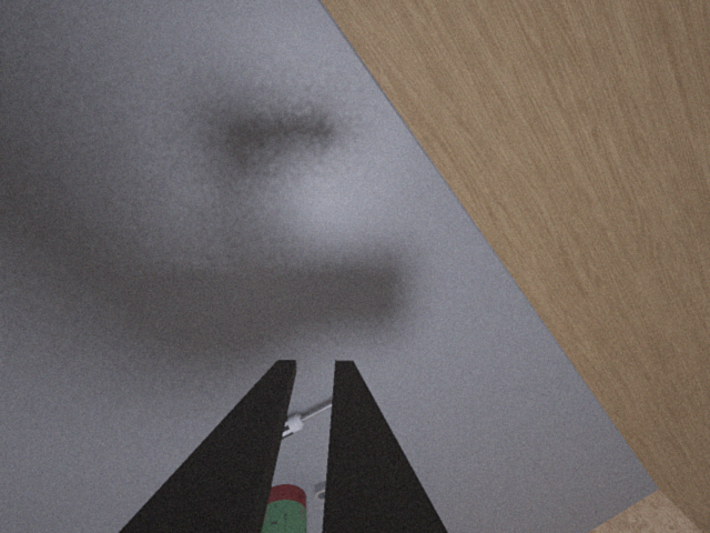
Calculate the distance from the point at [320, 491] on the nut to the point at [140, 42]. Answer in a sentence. The distance is about 38 centimetres.
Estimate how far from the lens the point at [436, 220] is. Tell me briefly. Approximately 23.3 centimetres.
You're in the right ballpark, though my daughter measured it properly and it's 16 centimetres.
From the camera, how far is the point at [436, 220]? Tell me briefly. 16 centimetres, as you mentioned.
